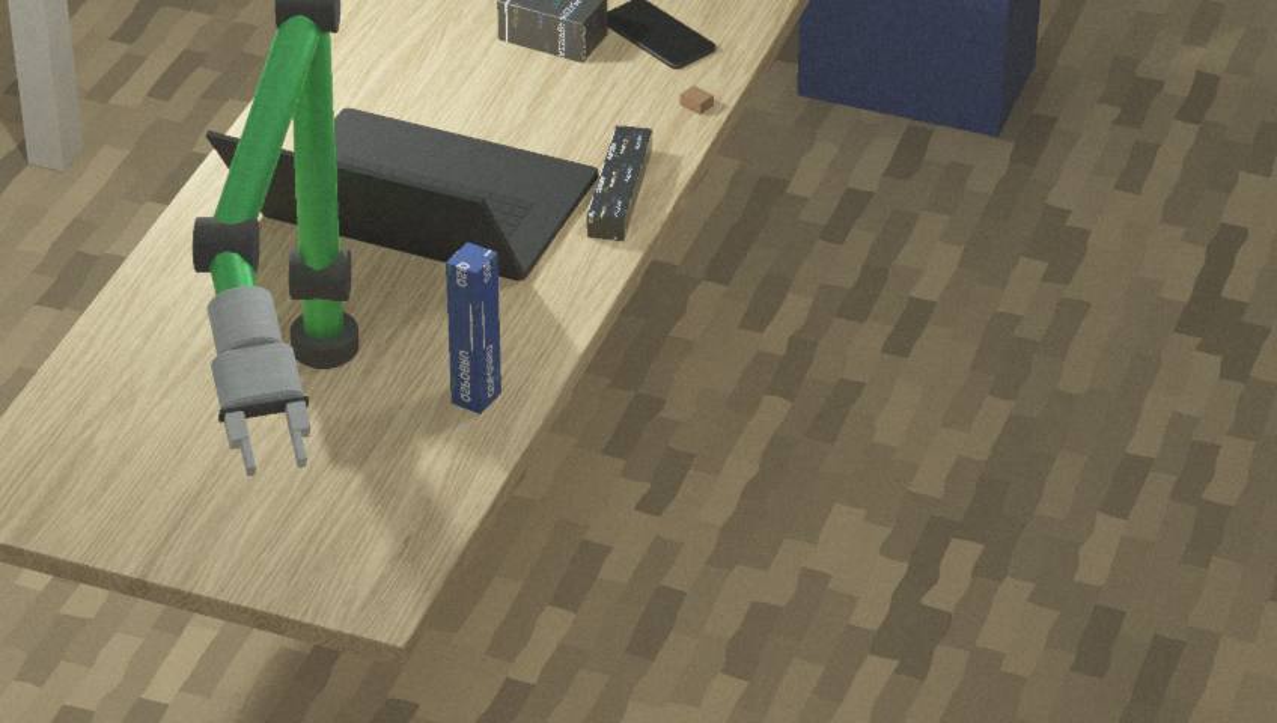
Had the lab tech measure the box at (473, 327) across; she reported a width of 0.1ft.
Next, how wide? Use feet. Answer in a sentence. No need to estimate: it's 0.1ft.
